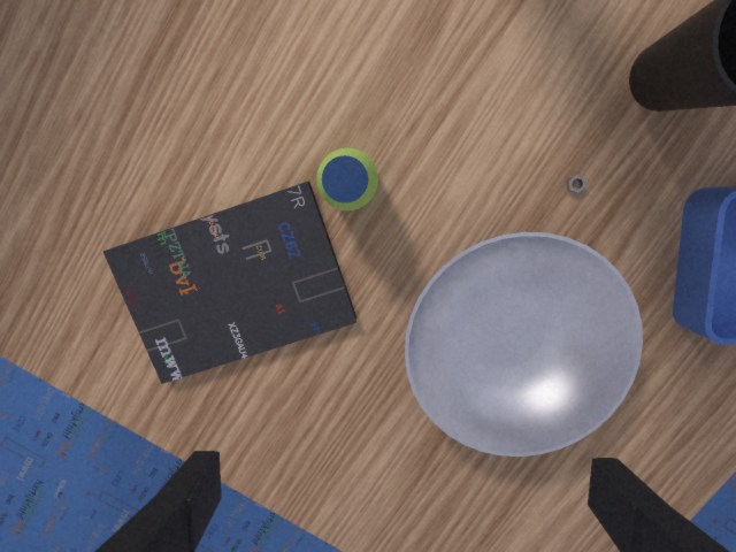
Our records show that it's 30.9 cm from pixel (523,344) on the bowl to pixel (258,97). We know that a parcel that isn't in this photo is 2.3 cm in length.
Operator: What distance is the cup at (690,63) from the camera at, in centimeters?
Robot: 28.7
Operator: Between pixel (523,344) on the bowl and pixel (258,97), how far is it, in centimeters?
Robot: 30.9
